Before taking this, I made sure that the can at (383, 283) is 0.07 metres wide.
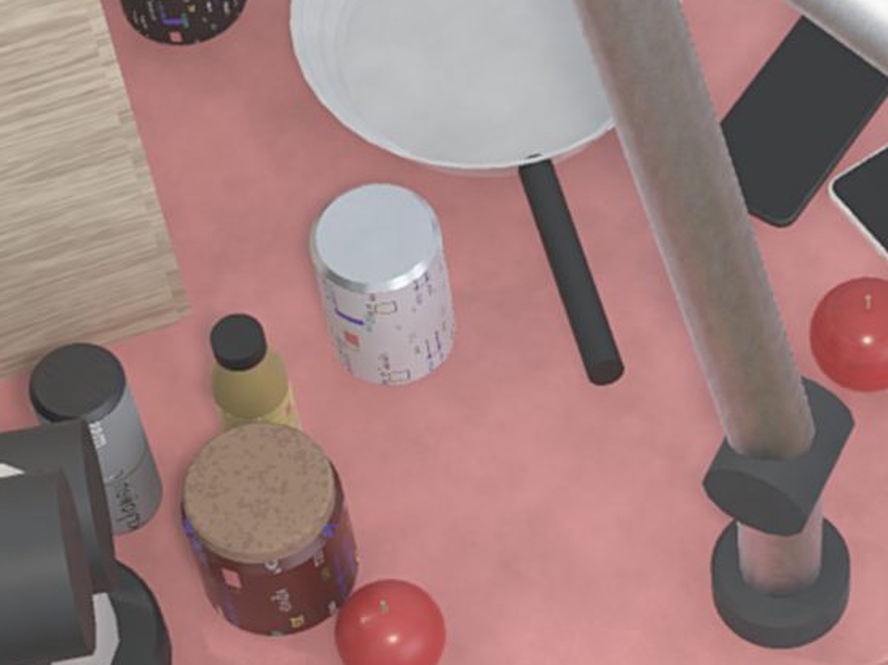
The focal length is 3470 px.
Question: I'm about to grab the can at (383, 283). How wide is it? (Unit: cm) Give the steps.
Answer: Real size ≈ 7.0 cm (your figure)
So the width is 7.0 cm.
